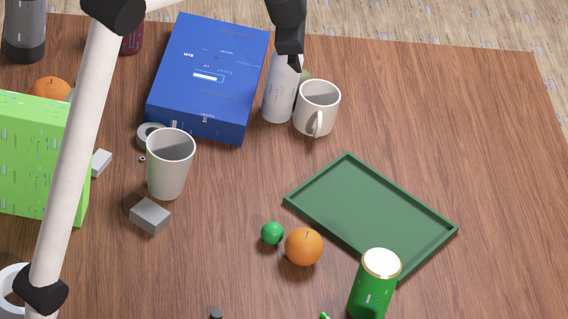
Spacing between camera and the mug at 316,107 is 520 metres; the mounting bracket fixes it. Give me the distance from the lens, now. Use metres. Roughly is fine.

It looks closer to 2.2 metres, so I'd double-check that 520 metres.

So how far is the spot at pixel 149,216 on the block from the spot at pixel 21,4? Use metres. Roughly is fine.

0.5 metres

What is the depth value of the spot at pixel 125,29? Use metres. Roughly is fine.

1.4 metres

